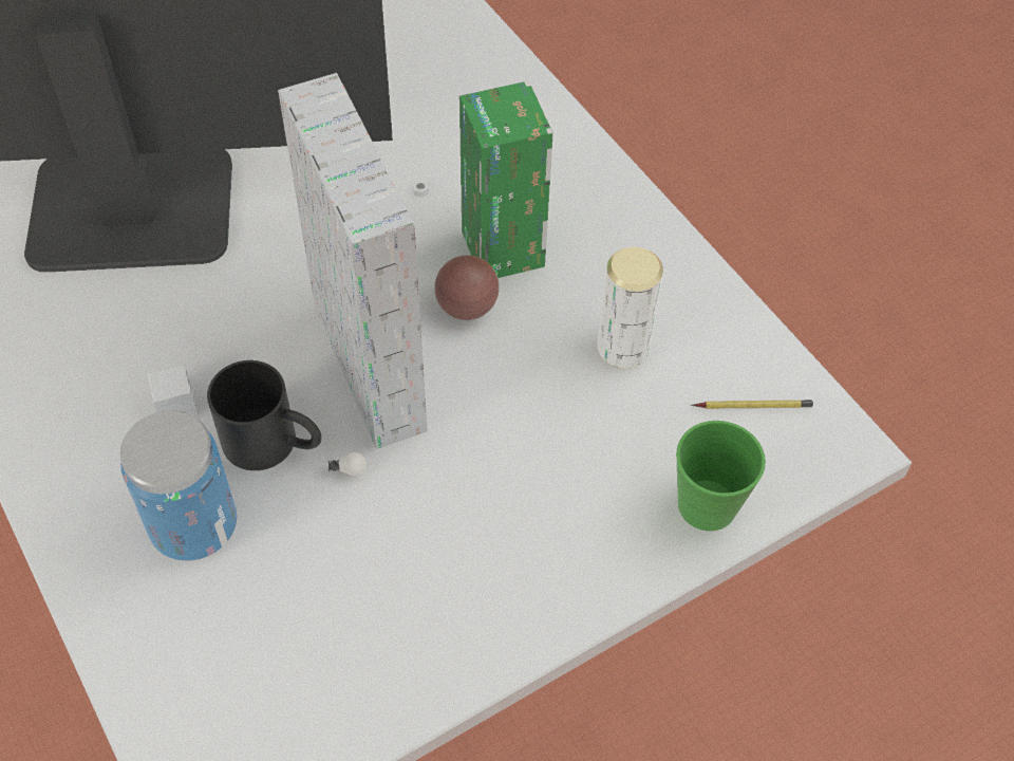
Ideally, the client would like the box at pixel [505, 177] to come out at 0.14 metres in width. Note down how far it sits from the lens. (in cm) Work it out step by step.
Real size ≈ 9.3 cm
Edges: (460, 180), (549, 178)
Size in the image = sqrt((549 - 460)^2 + (180 - 178)^2) = 89 px
Focal length ≈ 1340 px
Depth = focal length * real size / size in the image = 1340 * 9.3 / 89 = 140.0 cm
